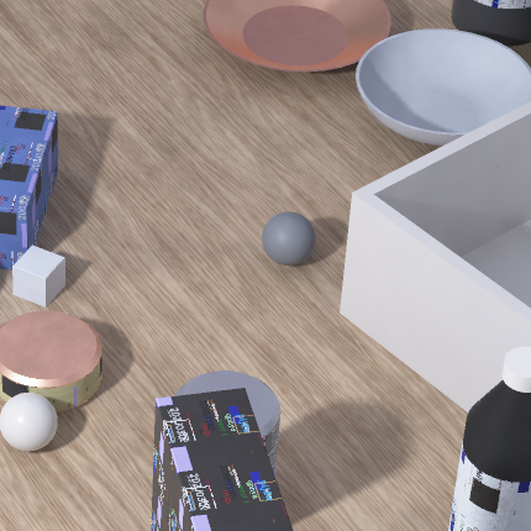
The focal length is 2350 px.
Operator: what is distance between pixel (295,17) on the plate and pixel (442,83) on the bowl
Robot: 0.16 meters
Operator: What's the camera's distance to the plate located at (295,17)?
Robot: 2.13 meters
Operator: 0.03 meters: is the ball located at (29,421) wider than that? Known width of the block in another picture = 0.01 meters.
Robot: yes
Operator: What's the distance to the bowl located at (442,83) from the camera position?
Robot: 2.06 meters
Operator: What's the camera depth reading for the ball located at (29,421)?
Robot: 1.7 meters
